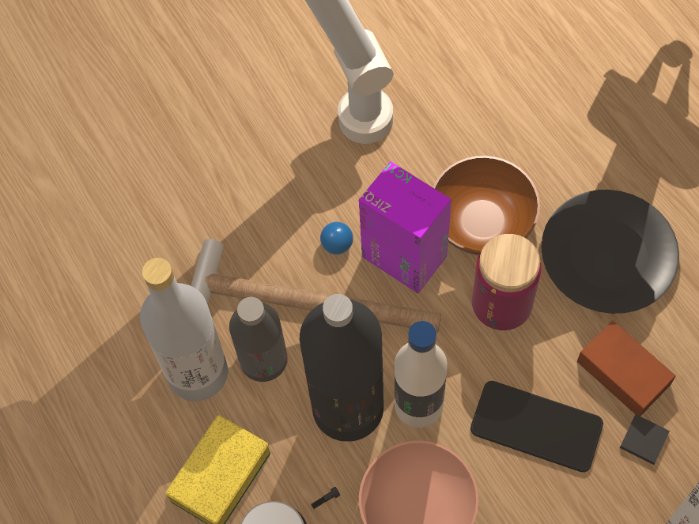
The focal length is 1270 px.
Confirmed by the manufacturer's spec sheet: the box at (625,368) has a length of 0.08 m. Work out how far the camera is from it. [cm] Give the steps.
Physical size ≈ 8.0 cm (your figure)
Edge pixels: (593, 339), (658, 397)
Size in pixels = √((658 - 593)² + (397 - 339)²) = 87 px
Depth = focal length · physical size / size in pixels = 1270 · 8.0 / 87 = 116.8 cm
